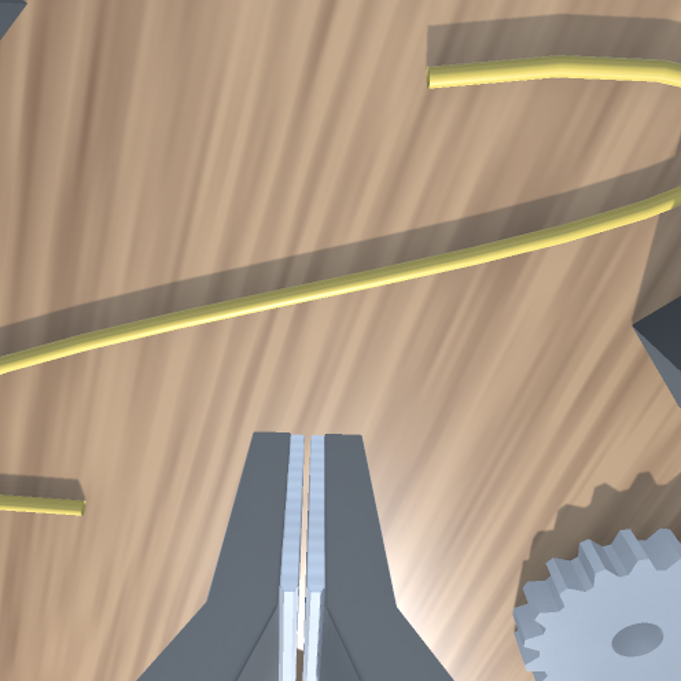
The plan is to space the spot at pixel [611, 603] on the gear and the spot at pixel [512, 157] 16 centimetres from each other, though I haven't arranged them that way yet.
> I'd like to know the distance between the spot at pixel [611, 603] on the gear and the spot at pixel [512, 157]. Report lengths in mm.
116mm
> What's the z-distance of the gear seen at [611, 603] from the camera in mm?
158mm
